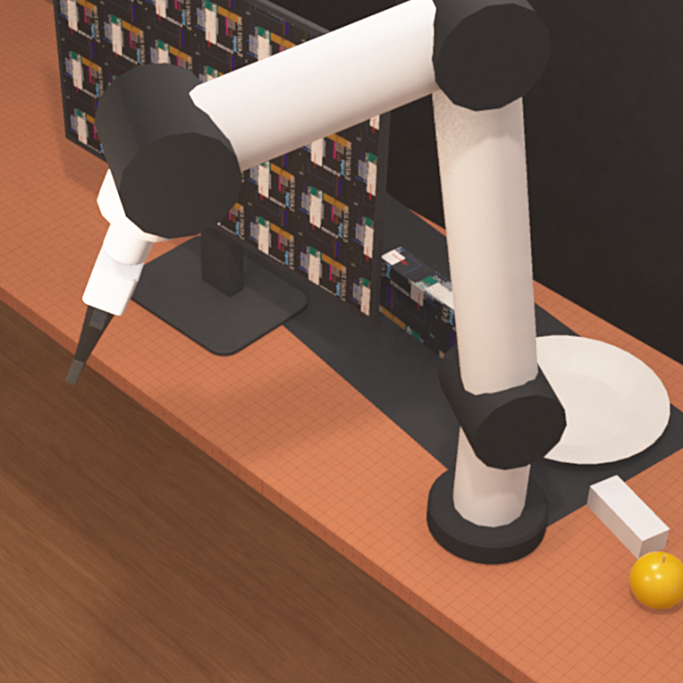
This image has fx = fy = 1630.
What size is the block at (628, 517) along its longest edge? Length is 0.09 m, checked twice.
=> 0.09 m
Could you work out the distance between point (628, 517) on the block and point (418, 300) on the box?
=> 0.36 m
